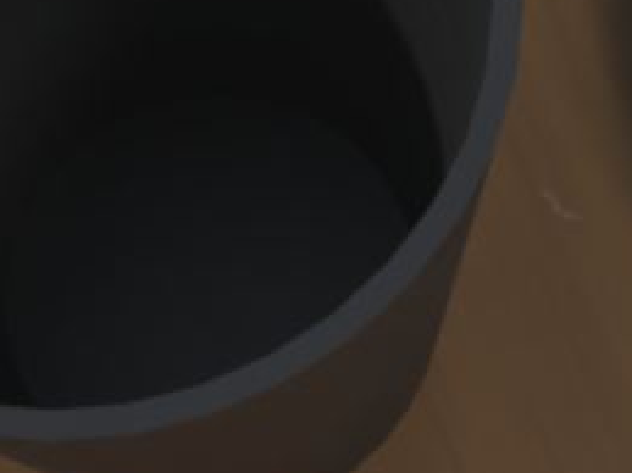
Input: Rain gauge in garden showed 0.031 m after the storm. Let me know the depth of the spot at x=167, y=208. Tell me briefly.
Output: Relative to the camera, the spot at x=167, y=208 sits at a depth of 0.349 m.
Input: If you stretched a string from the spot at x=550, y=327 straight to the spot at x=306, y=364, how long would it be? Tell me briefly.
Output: The spot at x=550, y=327 and the spot at x=306, y=364 are 0.107 m apart.
